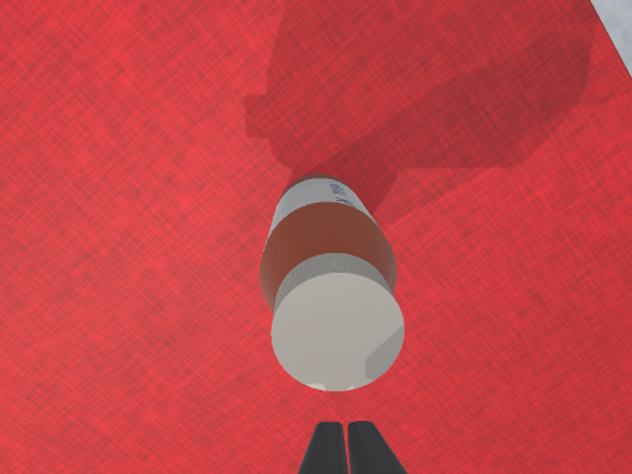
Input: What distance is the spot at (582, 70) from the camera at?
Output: ~7.1 inches
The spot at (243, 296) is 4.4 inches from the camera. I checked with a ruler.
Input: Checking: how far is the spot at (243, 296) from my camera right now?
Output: 4.4 inches
